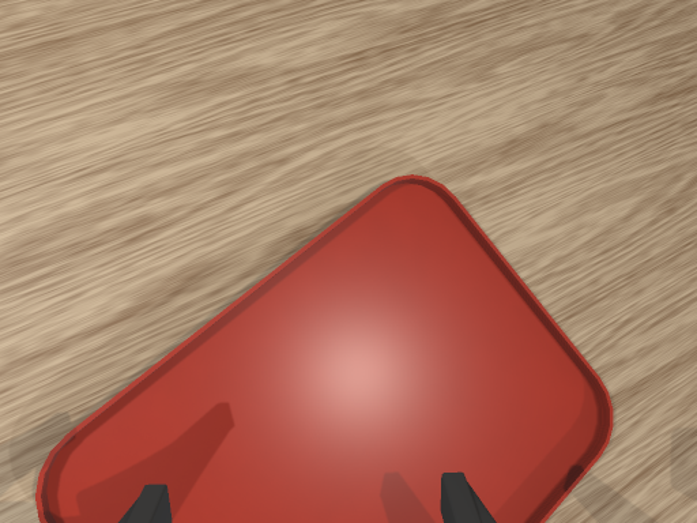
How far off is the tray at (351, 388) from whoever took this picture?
approximately 32.4cm
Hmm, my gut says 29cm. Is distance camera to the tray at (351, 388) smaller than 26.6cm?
nope
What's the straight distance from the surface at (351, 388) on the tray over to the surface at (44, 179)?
approximately 20.9cm
